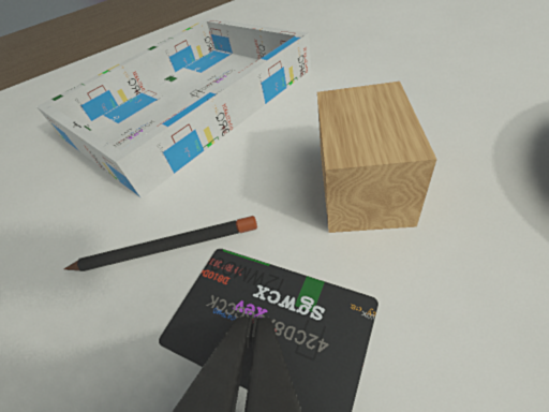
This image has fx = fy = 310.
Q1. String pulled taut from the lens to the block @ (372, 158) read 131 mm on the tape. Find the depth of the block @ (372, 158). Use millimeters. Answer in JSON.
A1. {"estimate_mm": 131}

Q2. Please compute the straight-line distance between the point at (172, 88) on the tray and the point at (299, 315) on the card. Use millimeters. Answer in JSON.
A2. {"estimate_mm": 254}

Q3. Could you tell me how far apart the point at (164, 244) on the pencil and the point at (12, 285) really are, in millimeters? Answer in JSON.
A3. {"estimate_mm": 92}

